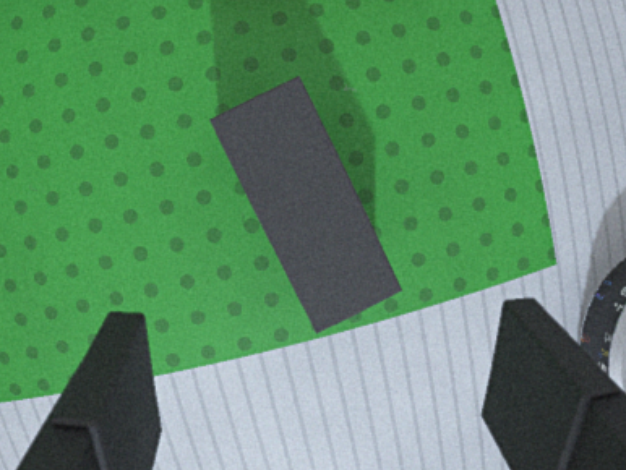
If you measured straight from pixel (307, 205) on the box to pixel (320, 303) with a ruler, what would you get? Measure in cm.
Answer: 3.4cm
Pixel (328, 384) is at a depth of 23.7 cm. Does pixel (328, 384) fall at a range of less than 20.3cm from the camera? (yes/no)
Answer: no
